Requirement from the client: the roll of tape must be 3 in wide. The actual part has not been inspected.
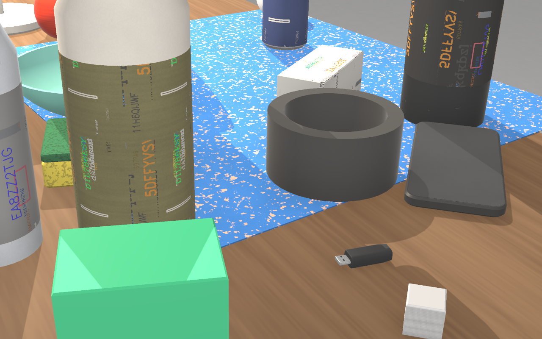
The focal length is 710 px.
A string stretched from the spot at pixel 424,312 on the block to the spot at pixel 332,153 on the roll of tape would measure 6 in.
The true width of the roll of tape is 4 in.
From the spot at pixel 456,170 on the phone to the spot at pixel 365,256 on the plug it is 6 in.
